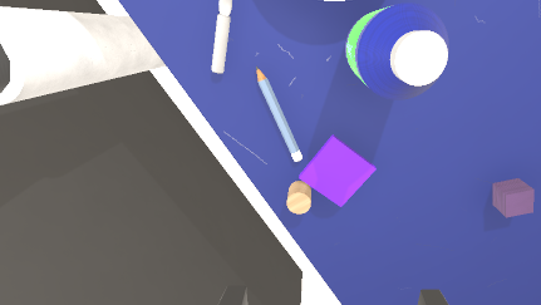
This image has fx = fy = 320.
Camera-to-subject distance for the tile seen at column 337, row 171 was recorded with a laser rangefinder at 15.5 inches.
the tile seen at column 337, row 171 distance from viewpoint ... 15.5 inches.
